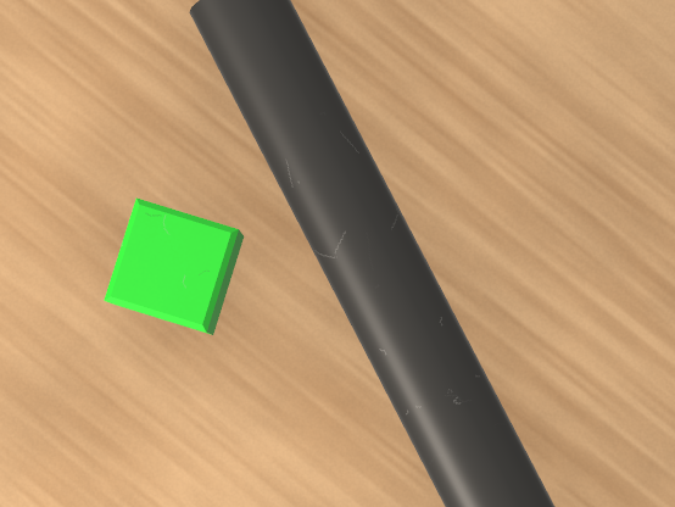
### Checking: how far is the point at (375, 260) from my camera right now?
~57.1 centimetres

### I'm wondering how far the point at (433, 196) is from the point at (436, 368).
~5.2 centimetres

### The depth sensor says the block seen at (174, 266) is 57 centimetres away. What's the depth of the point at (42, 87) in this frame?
~60.1 centimetres

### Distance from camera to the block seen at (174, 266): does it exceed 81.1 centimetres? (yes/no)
No

